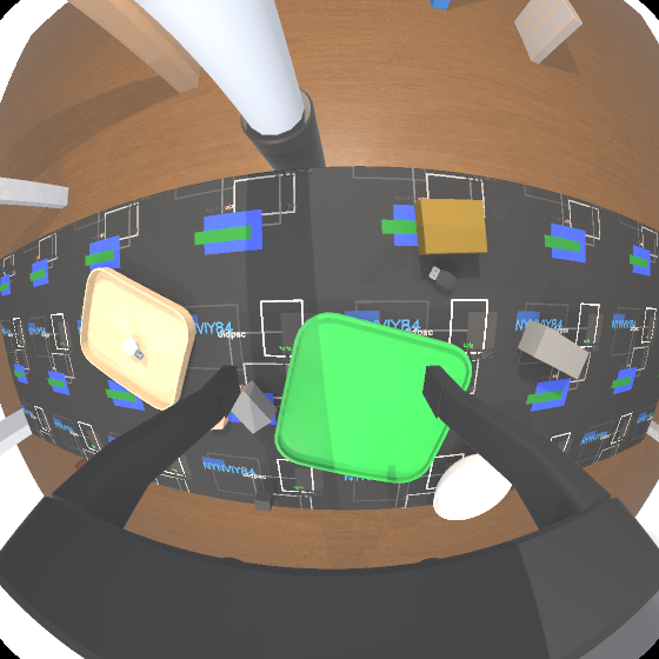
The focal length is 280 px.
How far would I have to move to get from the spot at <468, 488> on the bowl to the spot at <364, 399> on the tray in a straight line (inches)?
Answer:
~10.1in
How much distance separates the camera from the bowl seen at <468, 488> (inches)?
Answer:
~14.7in
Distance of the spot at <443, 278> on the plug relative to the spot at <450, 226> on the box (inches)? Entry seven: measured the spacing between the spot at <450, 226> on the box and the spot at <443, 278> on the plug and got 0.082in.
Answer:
Roughly 2.4in. The 0.082in figure must have the wrong number or unit.
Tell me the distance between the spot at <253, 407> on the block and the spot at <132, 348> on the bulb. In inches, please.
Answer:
~7.9in
